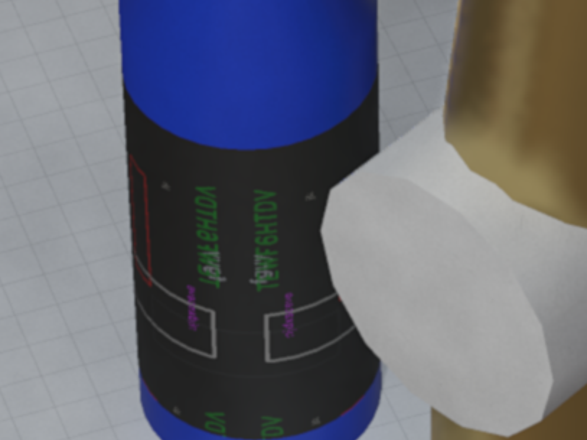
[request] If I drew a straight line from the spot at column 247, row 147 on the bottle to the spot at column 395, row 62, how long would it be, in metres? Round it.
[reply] 0.2
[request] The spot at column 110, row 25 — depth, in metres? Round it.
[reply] 1.7
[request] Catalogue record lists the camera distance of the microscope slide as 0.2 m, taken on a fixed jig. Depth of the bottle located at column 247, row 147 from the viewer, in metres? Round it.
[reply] 1.4
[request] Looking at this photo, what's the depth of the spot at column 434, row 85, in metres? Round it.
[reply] 1.6
